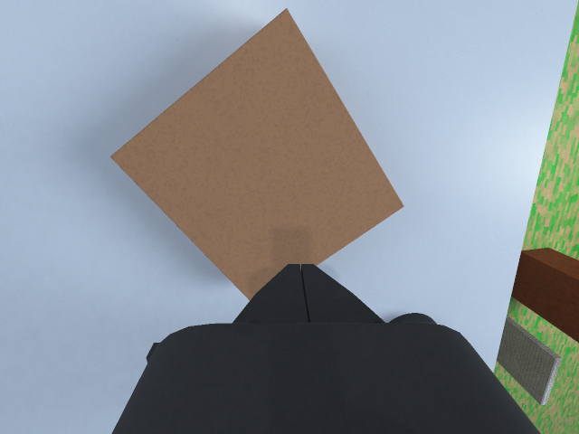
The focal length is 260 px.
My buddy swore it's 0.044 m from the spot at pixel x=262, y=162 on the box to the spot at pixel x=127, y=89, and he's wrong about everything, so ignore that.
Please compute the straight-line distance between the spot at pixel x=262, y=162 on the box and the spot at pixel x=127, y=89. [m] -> Approximately 0.146 m
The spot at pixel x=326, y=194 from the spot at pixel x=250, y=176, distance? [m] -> Approximately 0.072 m
